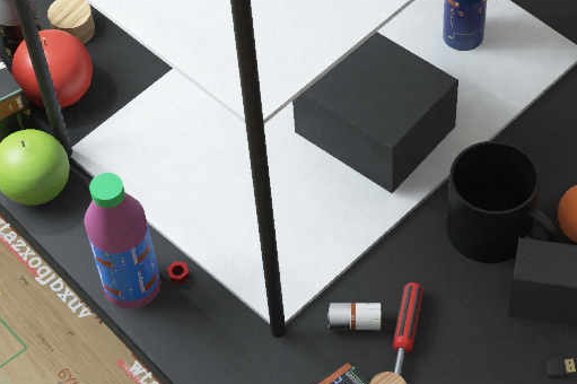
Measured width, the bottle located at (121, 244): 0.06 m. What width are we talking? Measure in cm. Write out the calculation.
Actual span ≈ 6.0 cm (given)
There's nothing to calculate: the width is 6.0 cm.
